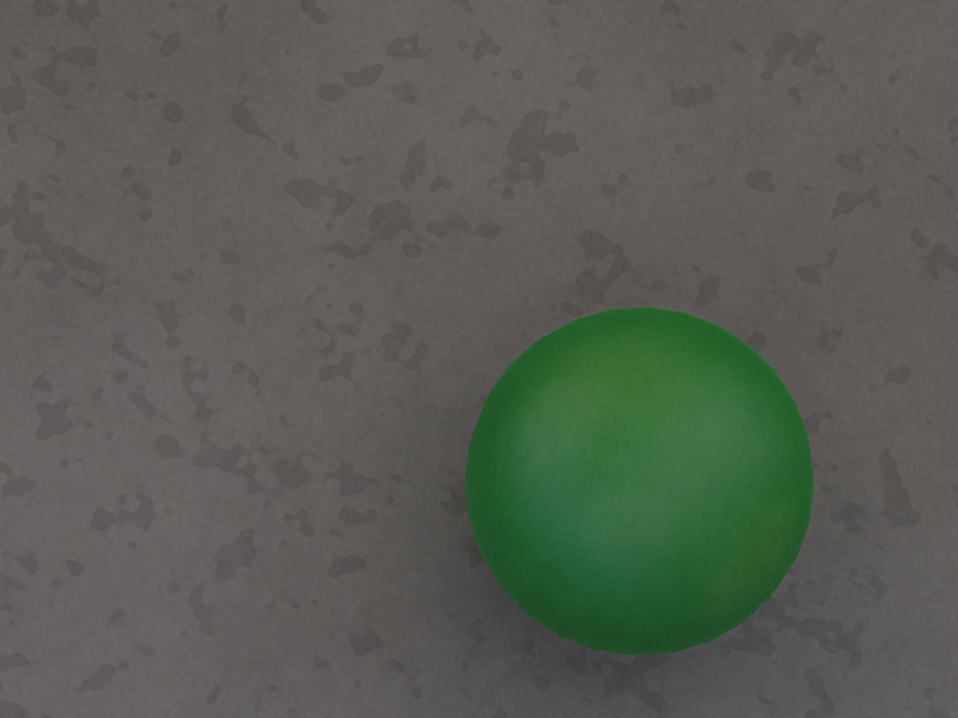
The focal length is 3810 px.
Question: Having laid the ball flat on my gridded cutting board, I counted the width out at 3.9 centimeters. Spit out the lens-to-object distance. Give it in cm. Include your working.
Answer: Physical size = 3.9 cm (your figure)
Endpoints: (478, 419), (802, 543)
Size in pixels = √((802 − 478)² + (543 − 419)²) = 347 px
Depth = focal length × physical size / size in pixels = 3810 × 3.9 / 347 = 42.8 cm
